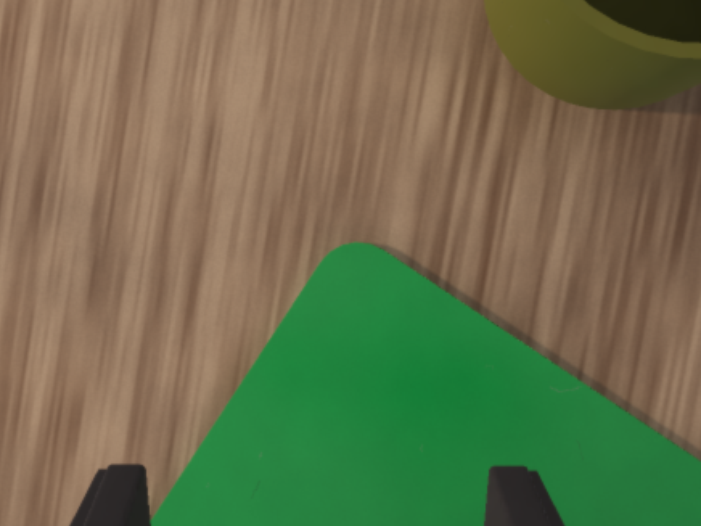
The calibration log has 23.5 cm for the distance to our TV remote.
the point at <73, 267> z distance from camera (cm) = 25.5
